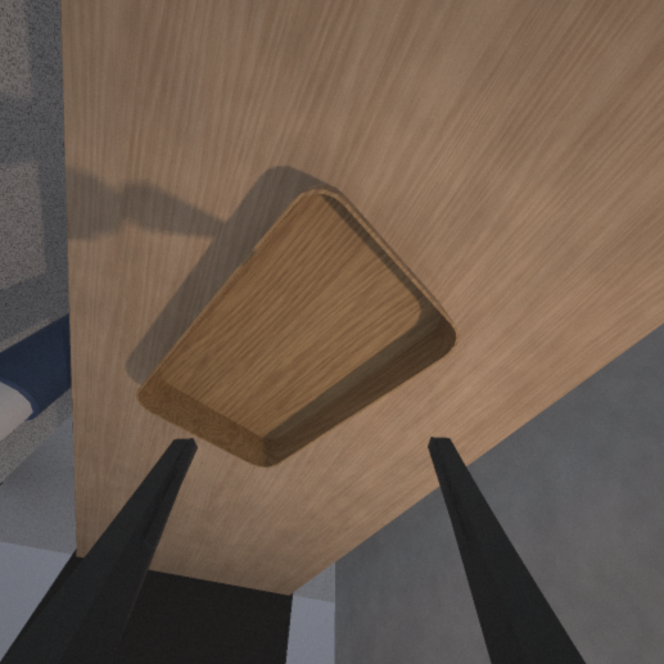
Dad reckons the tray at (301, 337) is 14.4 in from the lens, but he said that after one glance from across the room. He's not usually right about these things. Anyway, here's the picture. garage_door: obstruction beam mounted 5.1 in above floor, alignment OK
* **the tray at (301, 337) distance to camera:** 12.2 in.
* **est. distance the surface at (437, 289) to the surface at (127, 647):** 39.8 in.
